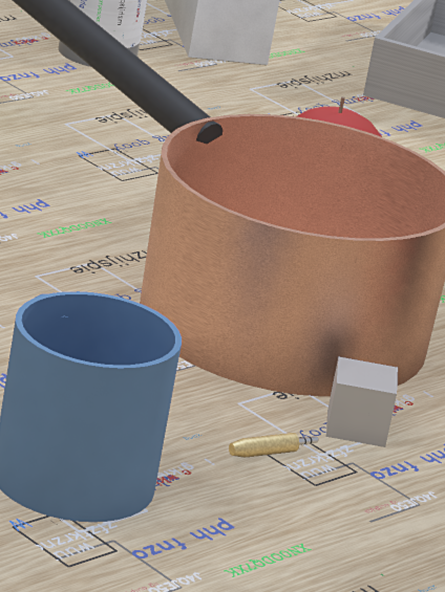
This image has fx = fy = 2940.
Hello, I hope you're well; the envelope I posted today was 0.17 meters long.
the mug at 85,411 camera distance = 1.4 meters.
